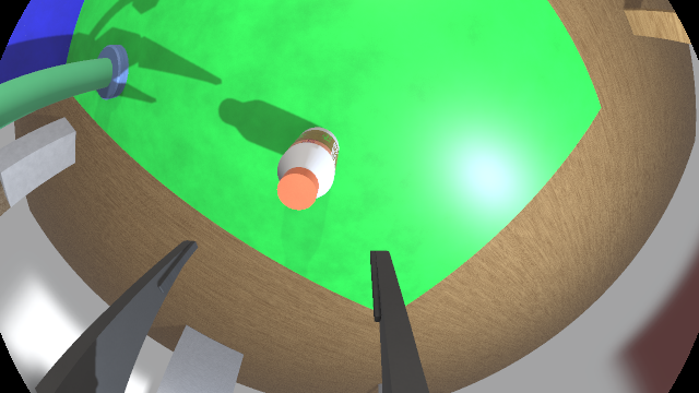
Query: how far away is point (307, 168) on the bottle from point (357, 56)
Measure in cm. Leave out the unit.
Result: 14.2
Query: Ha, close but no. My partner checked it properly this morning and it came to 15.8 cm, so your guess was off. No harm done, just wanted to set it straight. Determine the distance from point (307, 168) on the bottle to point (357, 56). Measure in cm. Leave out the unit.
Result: 15.8
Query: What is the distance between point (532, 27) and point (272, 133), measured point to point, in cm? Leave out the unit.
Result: 41.1
